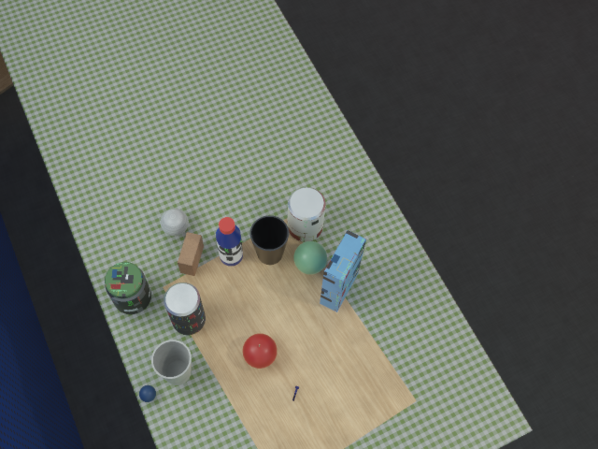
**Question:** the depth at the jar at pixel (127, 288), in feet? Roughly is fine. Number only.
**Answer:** 5

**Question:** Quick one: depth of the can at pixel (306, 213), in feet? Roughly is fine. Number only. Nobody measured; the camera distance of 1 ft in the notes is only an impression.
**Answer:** 5

